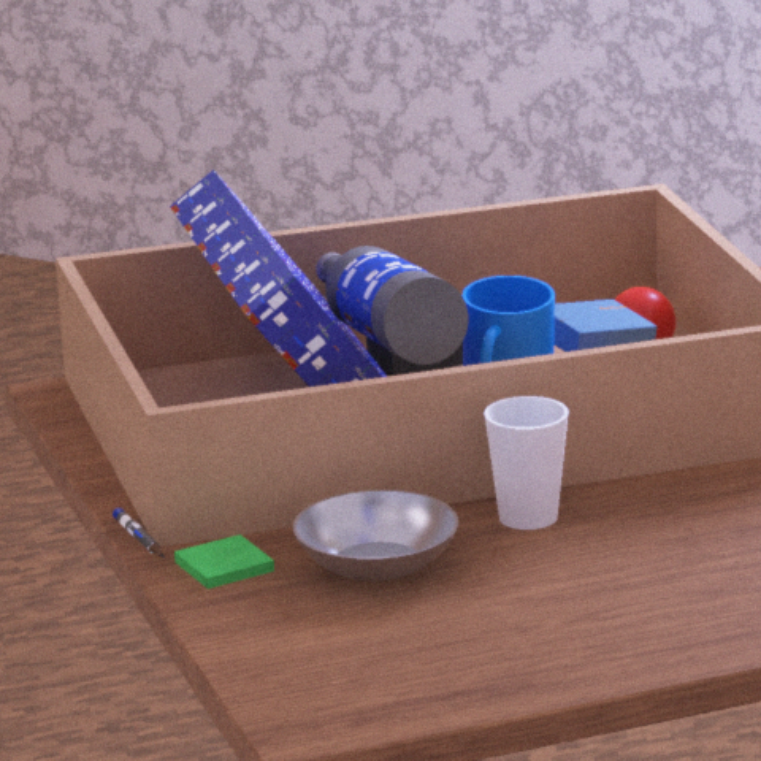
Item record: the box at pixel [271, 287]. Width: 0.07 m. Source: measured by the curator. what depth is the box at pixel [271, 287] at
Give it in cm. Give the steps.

Real span = 7.0 cm (from the question)
Edges: (247, 317), (300, 271)
Apparent span = √((300 - 247)² + (317 - 271)²) = 70 px
Focal length ≈ 3360 px
Depth = focal length × real span / apparent span = 3360 × 7.0 / 70 = 336.0 cm
